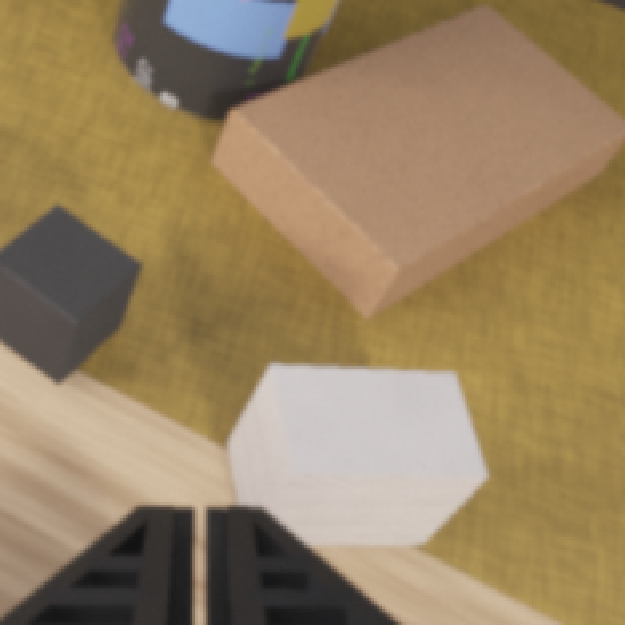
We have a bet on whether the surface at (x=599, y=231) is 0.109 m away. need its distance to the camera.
About 0.436 m.

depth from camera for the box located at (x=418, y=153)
About 0.383 m.

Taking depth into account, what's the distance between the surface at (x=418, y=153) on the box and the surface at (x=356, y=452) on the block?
About 0.144 m.

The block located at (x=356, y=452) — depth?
About 0.275 m.

